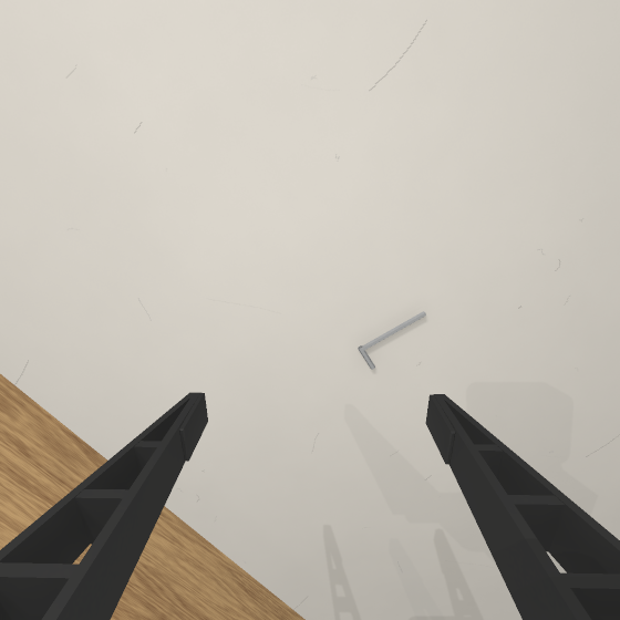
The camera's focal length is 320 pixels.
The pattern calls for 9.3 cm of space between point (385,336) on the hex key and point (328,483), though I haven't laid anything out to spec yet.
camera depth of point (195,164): 15.7 cm.
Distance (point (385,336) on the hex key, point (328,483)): 11.6 cm.
